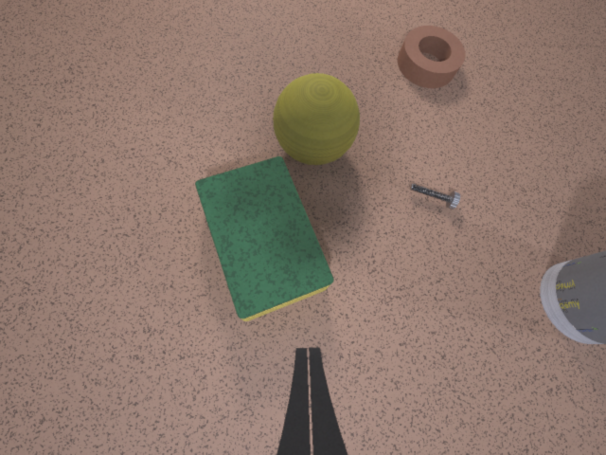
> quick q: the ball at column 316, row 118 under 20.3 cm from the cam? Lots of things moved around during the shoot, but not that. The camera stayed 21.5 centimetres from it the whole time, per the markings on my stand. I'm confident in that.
no
